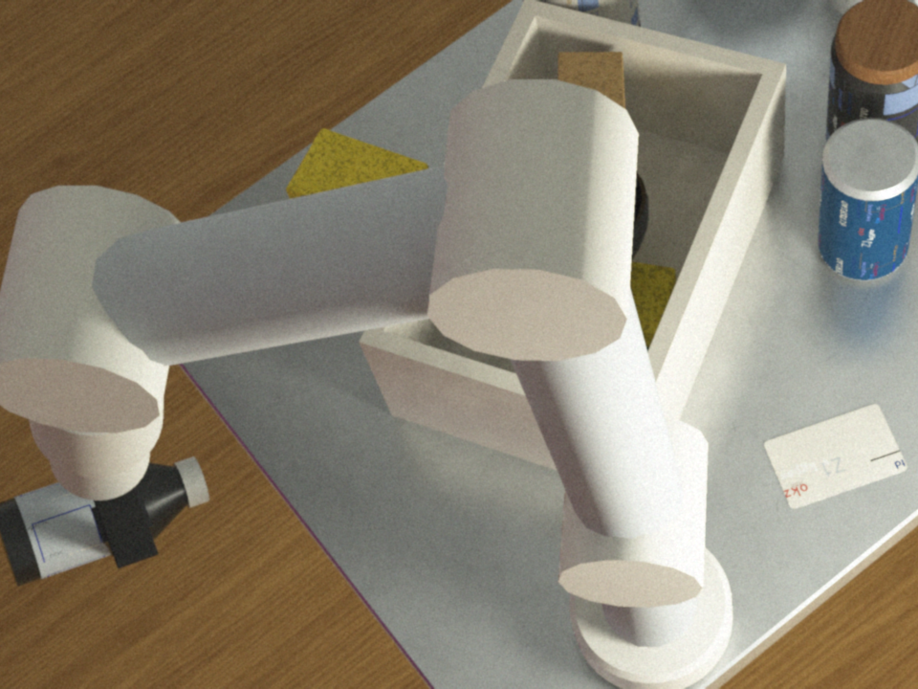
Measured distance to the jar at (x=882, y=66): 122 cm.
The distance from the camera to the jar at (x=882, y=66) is 122 cm.
